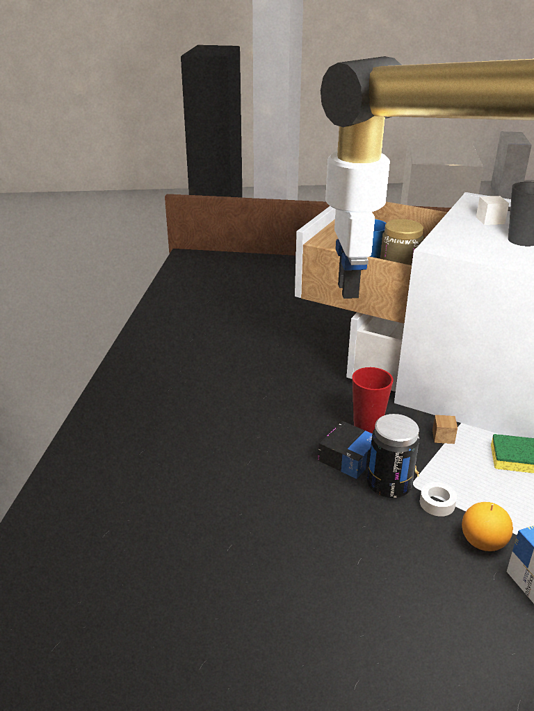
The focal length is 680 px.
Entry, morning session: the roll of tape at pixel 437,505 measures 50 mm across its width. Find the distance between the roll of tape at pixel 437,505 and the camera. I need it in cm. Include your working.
Real span ≈ 5.0 cm (as stated)
Edge pixels: (421, 496), (456, 502)
Apparent span = sqrt((456 - 421)^2 + (502 - 496)^2) = 36 px
Distance = focal length * real span / apparent span = 680 * 5.0 / 36 = 94.4 cm
